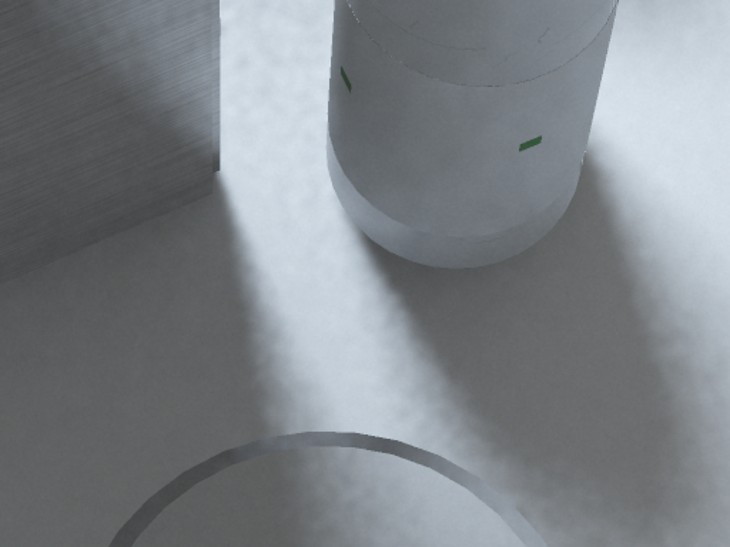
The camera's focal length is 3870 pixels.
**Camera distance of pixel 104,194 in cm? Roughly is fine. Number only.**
67

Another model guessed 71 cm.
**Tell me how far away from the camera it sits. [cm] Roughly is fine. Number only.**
67

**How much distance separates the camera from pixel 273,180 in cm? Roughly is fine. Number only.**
69

